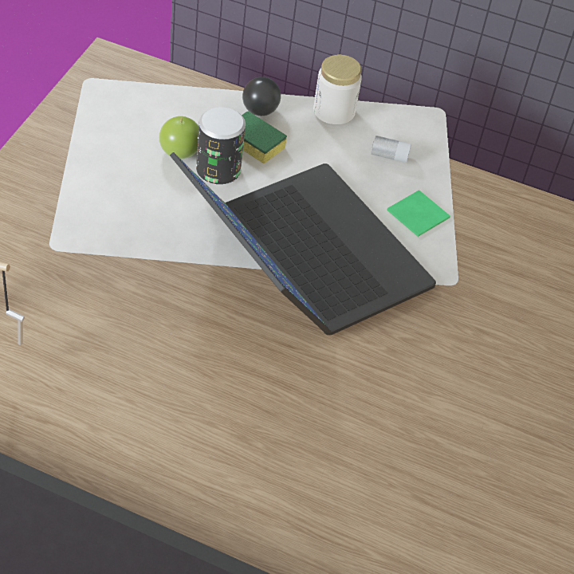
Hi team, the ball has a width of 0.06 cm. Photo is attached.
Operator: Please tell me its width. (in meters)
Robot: That 0.06 cm doesn't fit this picture. I'd estimate 0.06 metres.
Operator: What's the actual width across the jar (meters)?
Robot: 0.07 metres
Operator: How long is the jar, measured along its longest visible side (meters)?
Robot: 0.12 metres
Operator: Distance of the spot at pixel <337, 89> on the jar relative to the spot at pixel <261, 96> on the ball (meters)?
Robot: 0.13 metres
